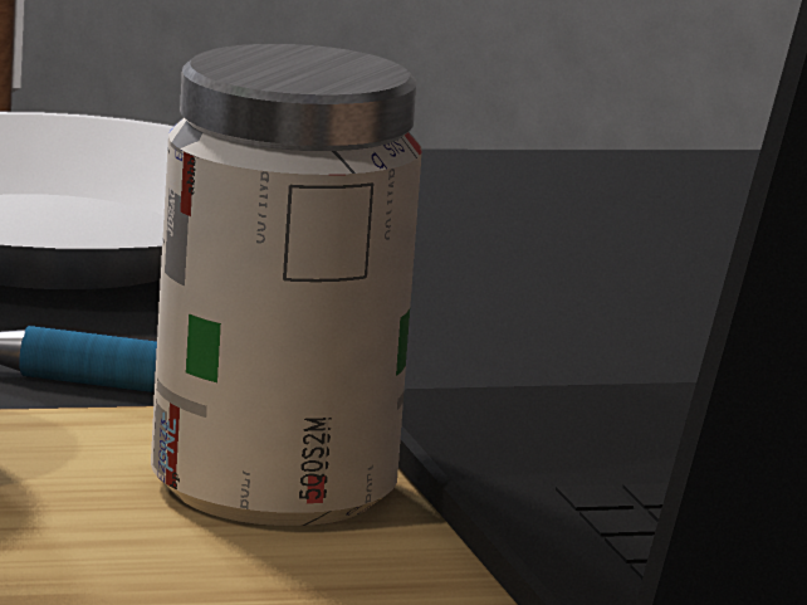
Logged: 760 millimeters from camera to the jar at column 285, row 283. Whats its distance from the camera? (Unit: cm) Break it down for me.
Distance ~ 76.0 cm (your figure)
Answer: 76.0 cm
